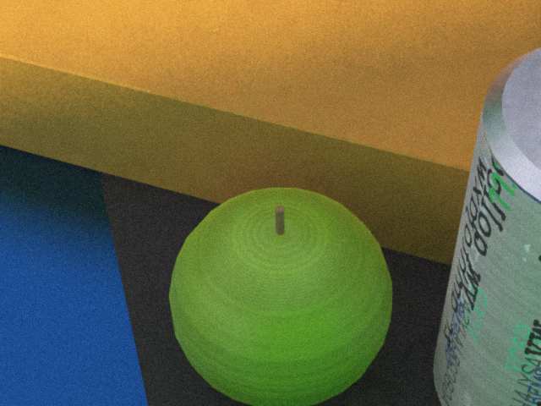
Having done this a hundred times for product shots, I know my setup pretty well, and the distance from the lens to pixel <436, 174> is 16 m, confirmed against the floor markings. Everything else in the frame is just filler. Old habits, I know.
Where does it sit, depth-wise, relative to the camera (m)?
About 0.335 m, going by the photo. Is 16 m a typo?
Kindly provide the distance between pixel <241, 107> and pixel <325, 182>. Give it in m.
I get 0.04 m.
